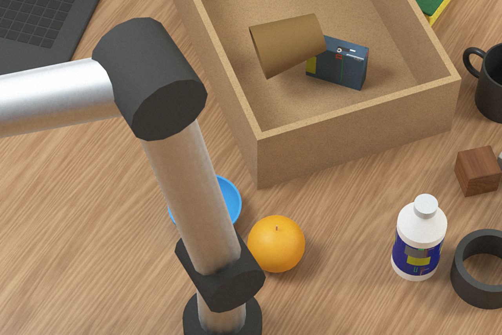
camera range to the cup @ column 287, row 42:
5.8 feet
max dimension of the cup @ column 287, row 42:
0.3 feet
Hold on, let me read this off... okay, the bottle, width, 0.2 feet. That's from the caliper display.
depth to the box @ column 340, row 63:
5.9 feet
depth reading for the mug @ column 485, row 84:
5.8 feet
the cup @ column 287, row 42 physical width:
0.2 feet
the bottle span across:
0.2 feet
